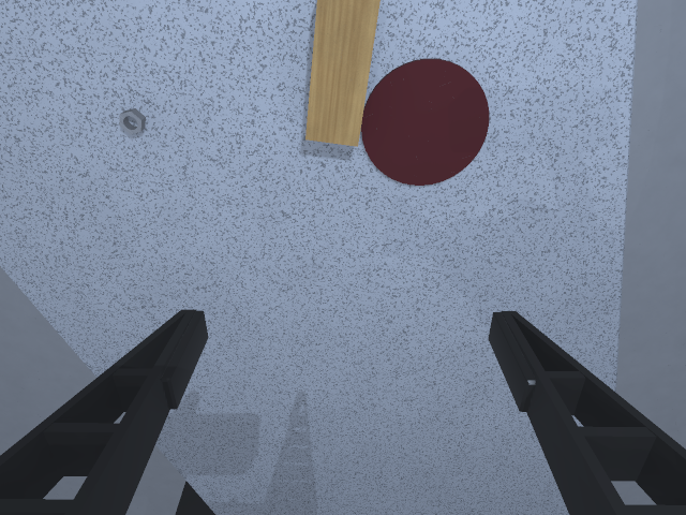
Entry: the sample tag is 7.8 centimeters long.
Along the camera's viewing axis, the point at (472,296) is 44 centimeters out.
